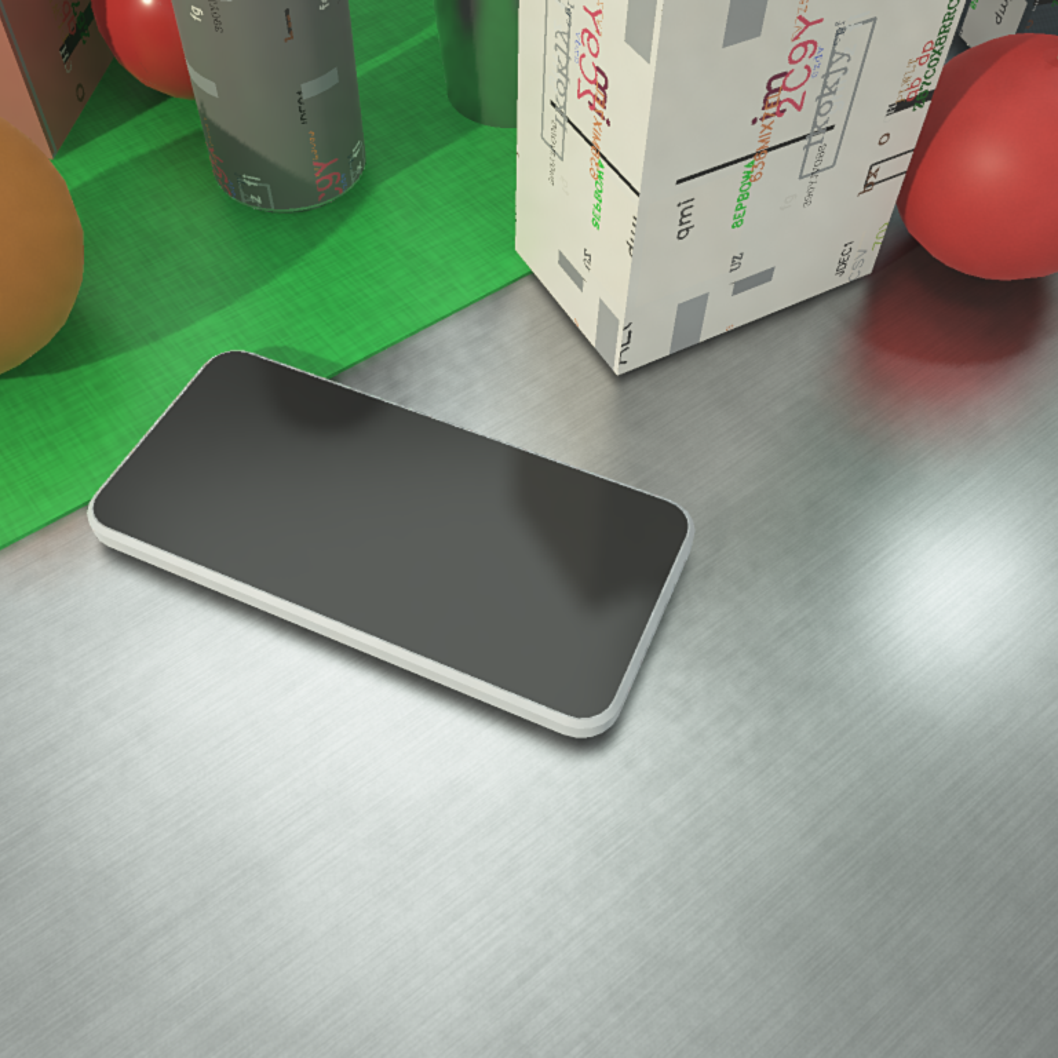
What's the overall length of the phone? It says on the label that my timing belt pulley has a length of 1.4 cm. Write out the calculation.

Distance from the camera ≈ 30.1 cm
Edges: (153, 425), (653, 632)
Apparent size = √((653 − 153)² + (632 − 425)²) = 541 px
Focal length ≈ 1130 px
Actual size = distance from the camera × apparent size / focal length = 30.1 × 541 / 1130 = 14.4 cm
